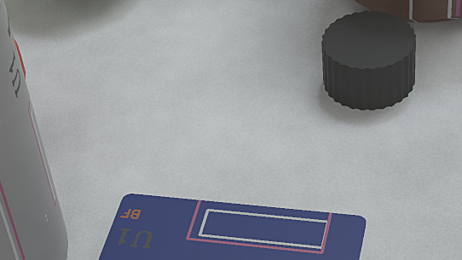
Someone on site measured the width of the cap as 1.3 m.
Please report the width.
1.3 m can't be right. It looks like about 1.3 in.
